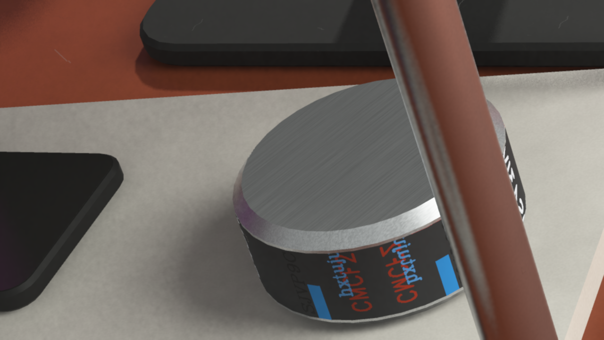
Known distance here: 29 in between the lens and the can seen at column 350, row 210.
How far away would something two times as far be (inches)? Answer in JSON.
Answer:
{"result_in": 58}
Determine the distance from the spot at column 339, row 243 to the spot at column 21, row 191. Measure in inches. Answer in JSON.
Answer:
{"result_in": 6.3}
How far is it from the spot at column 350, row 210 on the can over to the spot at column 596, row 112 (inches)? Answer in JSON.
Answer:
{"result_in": 4.3}
